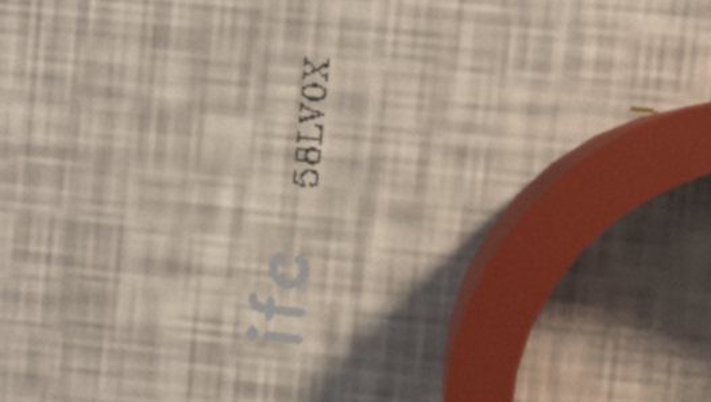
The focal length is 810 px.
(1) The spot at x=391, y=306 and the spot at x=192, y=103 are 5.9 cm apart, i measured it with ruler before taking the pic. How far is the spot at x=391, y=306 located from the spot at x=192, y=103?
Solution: 5.9 cm.
